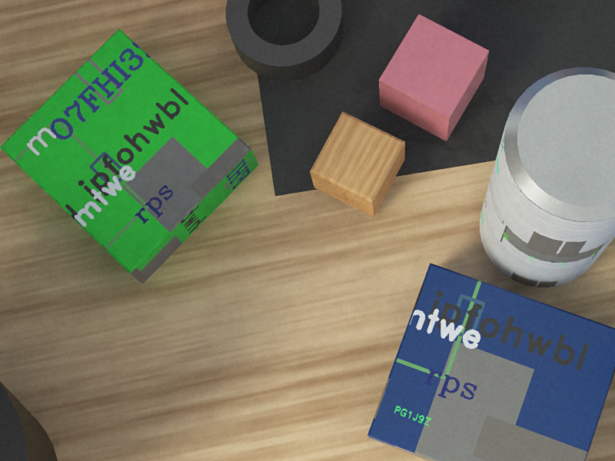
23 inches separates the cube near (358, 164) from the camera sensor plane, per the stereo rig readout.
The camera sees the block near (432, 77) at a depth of 23.1 inches.
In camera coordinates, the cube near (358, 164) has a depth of 23 inches.
